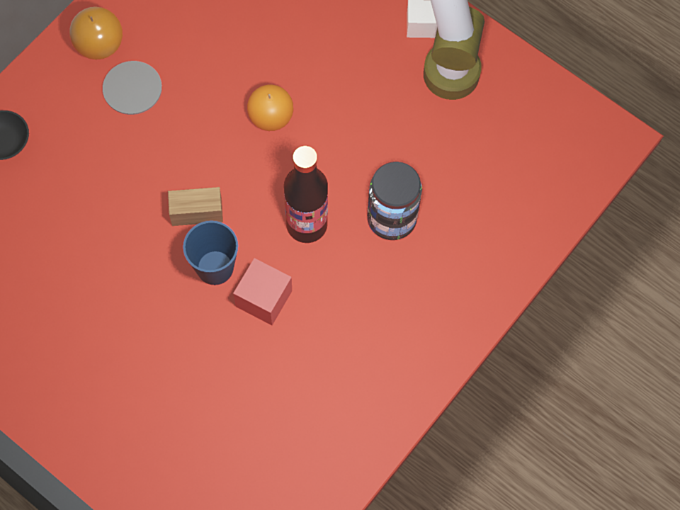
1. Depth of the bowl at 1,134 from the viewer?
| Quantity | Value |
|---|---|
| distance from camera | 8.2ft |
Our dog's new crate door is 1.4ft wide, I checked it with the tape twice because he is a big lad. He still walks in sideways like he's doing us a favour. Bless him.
8.2ft.
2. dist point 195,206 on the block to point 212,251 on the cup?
Approximately 0.3ft.
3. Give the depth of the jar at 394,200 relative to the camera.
Approximately 7.5ft.
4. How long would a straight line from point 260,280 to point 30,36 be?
Approximately 4.1ft.
